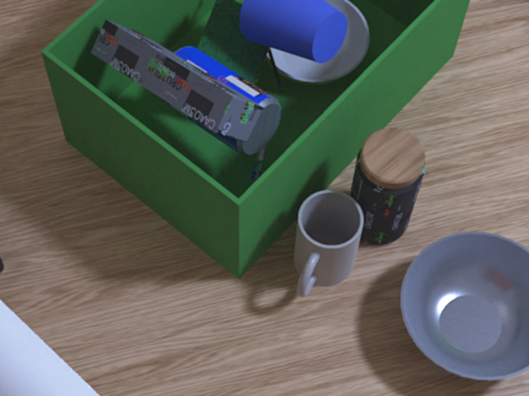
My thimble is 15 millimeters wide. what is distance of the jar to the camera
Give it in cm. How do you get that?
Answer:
True span ≈ 6.5 cm
Edge pixels: (352, 179), (417, 192)
Span in pixels = √((417 − 352)² + (192 − 179)²) = 66 px
Focal length ≈ 1090 px
Depth = focal length × true span ÷ span in pixels = 1090 × 6.5 ÷ 66 = 107.3 cm
